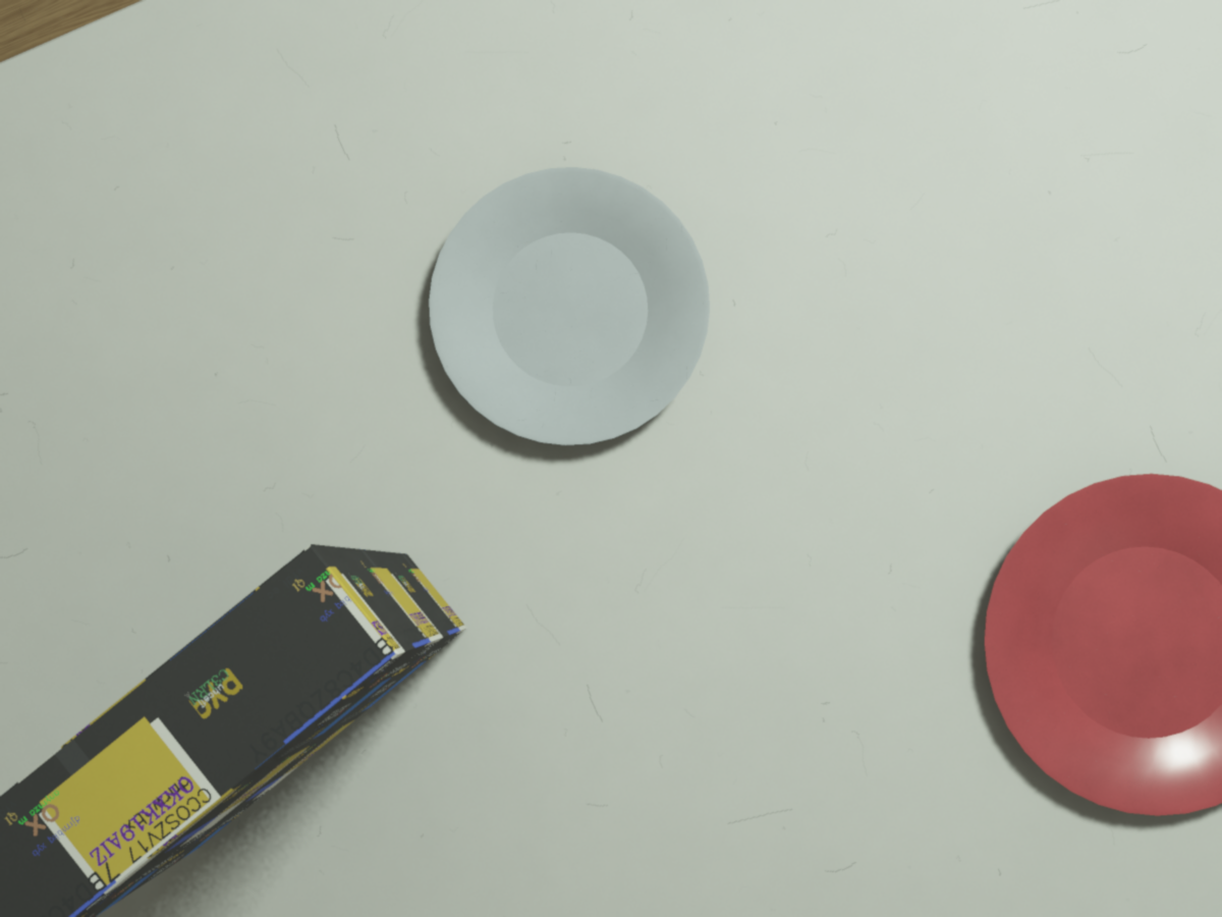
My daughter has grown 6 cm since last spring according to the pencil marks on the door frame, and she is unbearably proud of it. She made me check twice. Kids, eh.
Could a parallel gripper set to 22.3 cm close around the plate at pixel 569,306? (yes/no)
Yes
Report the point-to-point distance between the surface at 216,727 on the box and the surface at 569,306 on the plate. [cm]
38.1 cm
